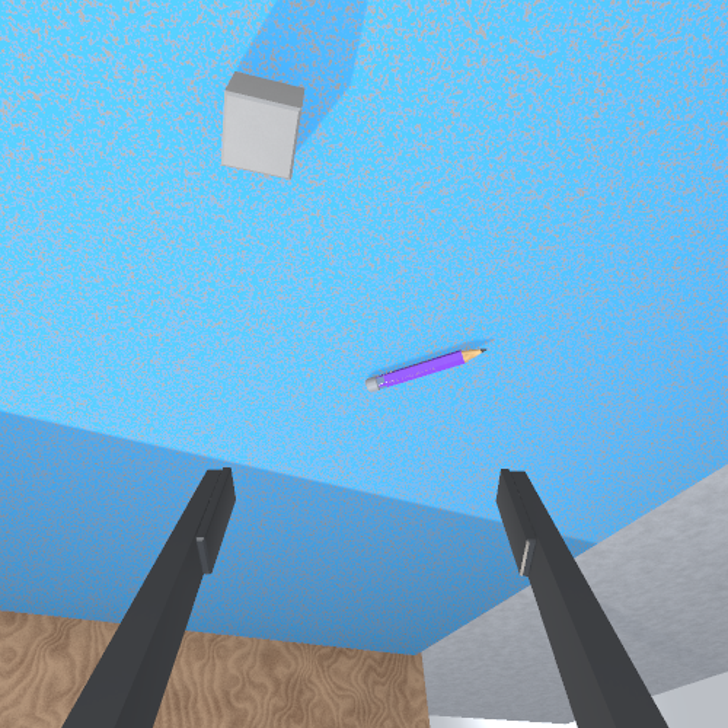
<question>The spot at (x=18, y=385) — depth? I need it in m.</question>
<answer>0.35</answer>
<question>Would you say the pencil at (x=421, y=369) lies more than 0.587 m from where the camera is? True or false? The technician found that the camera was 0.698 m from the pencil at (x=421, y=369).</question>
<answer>true</answer>
